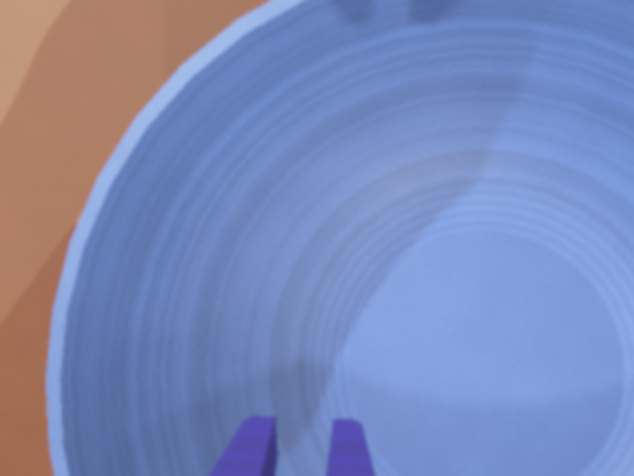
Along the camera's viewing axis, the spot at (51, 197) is 0.21 m out.
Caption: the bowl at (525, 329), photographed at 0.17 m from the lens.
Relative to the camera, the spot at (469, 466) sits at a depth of 0.17 m.
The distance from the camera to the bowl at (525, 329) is 0.17 m.
